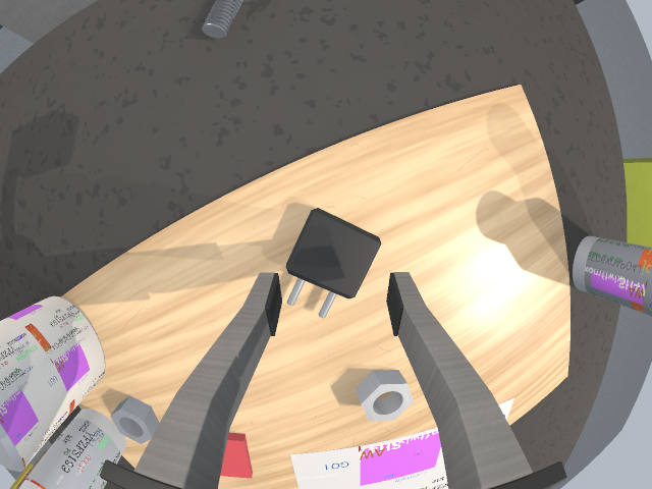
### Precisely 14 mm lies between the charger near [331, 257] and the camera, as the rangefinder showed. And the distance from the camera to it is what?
That 14 mm doesn't fit this picture. I'd estimate 14.3 centimeters.

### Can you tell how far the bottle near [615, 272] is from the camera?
Approx. 14 centimeters

